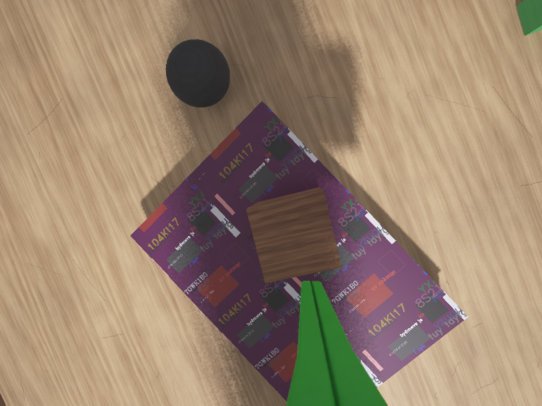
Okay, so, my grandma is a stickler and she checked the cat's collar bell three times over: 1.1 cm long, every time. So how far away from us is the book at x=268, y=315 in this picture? It's 20 cm away.
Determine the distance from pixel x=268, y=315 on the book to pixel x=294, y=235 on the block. Straight line: 7.9 cm.
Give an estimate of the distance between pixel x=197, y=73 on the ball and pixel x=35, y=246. About 20.7 cm, straight-line.
